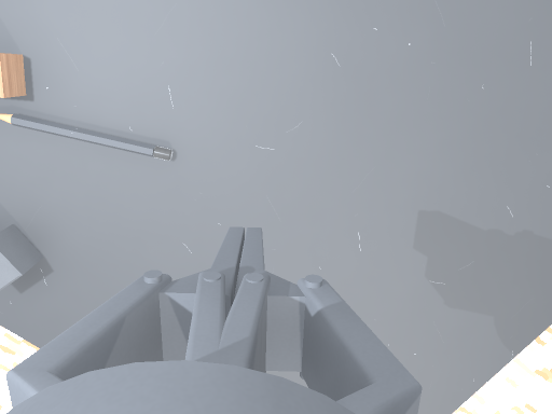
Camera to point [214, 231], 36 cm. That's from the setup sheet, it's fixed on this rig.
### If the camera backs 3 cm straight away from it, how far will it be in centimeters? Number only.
39

